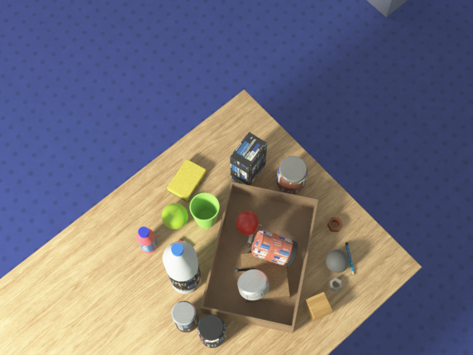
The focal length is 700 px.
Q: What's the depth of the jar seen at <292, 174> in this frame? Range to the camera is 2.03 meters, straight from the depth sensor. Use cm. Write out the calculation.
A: Distance from the camera ≈ 203.0 cm (as stated)
No estimate is needed, so the answer is 203.0 cm.
